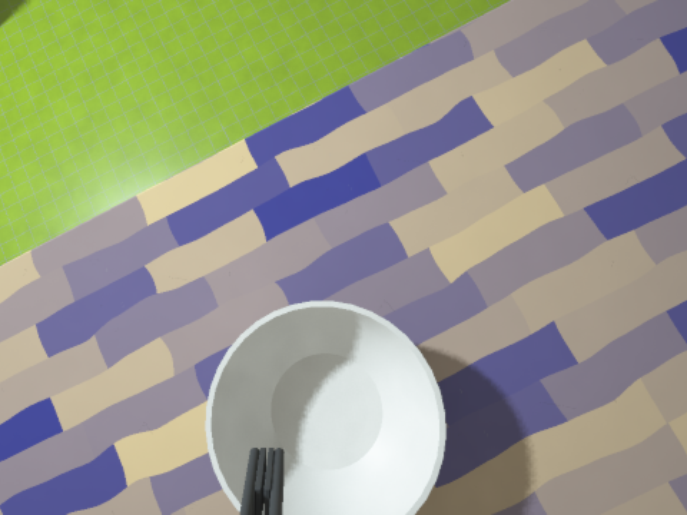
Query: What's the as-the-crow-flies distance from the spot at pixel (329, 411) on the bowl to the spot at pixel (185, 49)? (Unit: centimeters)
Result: 113.5
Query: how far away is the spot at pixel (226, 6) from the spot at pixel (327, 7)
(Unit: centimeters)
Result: 25.9
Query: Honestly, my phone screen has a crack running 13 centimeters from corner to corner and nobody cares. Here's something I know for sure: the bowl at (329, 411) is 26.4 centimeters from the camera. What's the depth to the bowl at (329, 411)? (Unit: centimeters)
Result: 26.4
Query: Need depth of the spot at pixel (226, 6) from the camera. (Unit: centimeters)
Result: 114.6
